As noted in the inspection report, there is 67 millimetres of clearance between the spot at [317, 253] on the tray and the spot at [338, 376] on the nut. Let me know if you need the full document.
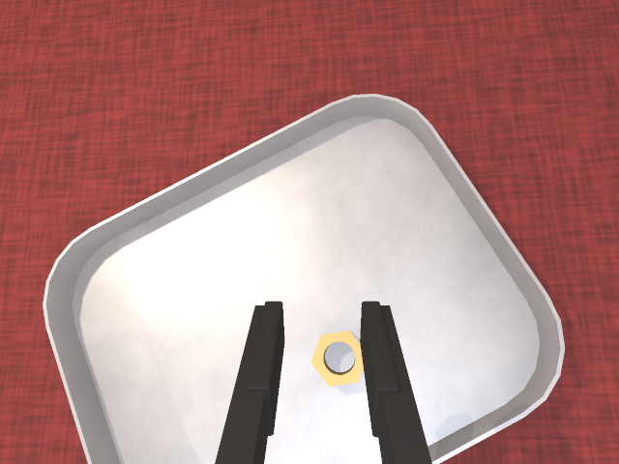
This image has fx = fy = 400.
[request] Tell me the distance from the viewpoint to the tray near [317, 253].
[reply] around 226 millimetres
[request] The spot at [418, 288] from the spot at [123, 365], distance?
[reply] around 170 millimetres
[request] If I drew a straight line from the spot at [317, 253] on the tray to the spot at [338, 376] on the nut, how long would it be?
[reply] 67 millimetres
